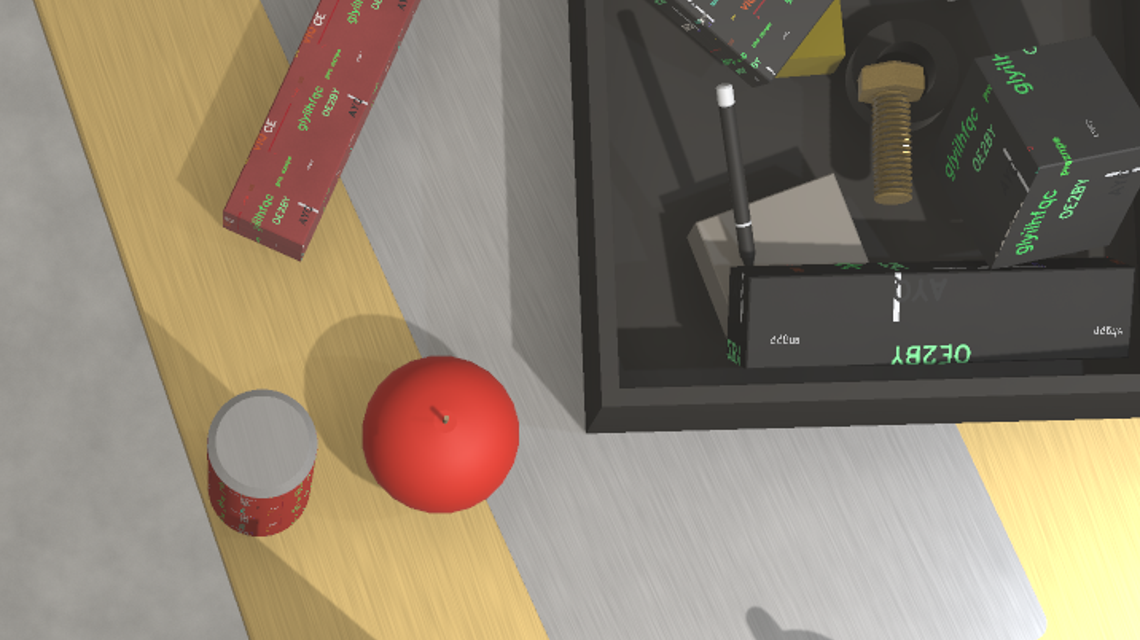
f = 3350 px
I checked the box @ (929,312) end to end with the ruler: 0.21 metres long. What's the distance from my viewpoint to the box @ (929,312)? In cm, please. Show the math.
Physical size = 21.0 cm (from the question)
Opposite edges: (728, 318), (1131, 306)
Size in the image = √((1131 − 728)² + (318 − 306)²) = 403 px
Distance = focal length × physical size ÷ size in the image = 3350 × 21.0 ÷ 403 = 174.6 cm
